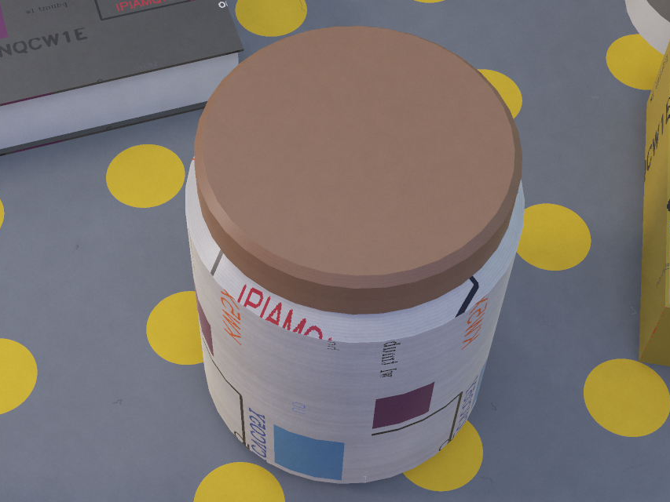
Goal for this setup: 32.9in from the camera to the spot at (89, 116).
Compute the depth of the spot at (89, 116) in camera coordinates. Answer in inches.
16.6in.

